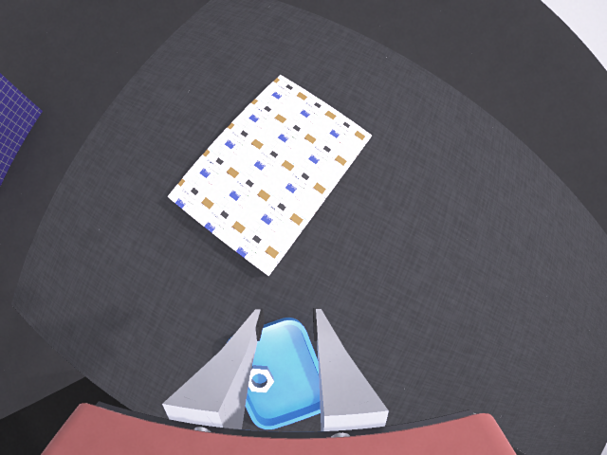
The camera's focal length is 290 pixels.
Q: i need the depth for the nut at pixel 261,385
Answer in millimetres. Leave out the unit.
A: 334
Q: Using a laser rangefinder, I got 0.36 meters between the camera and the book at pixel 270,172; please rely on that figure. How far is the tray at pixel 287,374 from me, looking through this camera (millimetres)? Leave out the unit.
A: 348
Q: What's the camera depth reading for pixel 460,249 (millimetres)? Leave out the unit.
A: 412
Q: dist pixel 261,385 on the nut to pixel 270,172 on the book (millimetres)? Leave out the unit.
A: 278
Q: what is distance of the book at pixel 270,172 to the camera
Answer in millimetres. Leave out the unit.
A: 360
